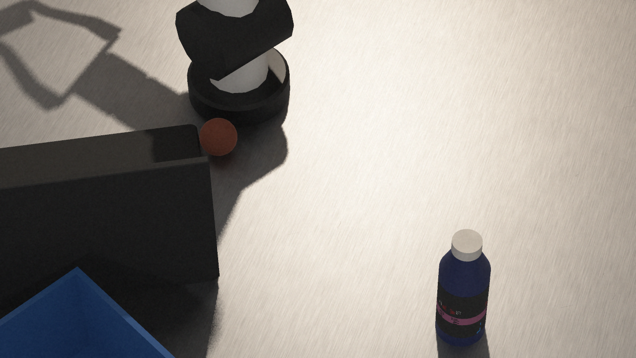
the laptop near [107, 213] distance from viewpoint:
1.58 m
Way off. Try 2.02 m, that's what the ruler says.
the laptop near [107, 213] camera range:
2.02 m
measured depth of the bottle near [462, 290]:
2.02 m
